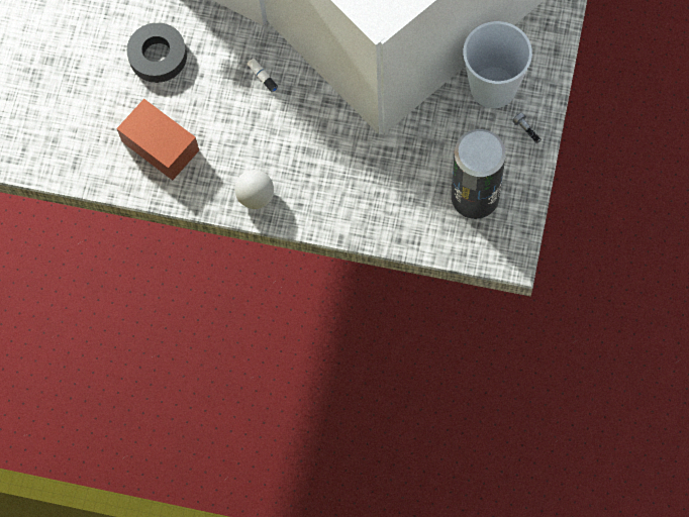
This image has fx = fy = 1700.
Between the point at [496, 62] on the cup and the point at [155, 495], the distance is 90 centimeters.
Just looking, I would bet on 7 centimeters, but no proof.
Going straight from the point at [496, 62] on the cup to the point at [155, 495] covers 90 centimeters.
